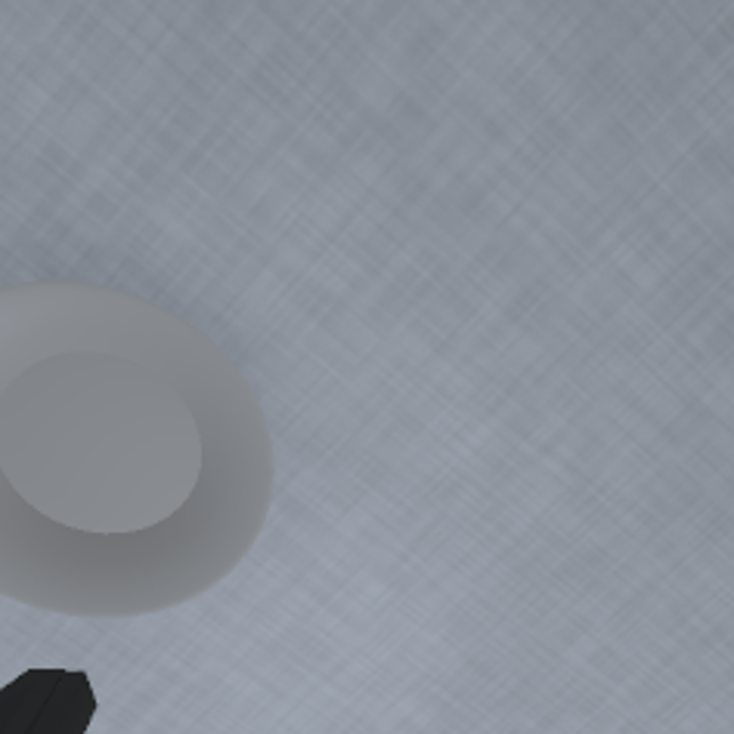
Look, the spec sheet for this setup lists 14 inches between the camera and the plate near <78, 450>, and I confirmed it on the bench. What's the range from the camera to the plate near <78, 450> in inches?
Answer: From what you told me, 14 inches.
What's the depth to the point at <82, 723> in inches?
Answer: 3.5 inches.
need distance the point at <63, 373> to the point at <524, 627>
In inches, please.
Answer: 8.4 inches
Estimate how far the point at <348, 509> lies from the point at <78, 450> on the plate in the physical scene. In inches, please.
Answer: I get 4.1 inches.
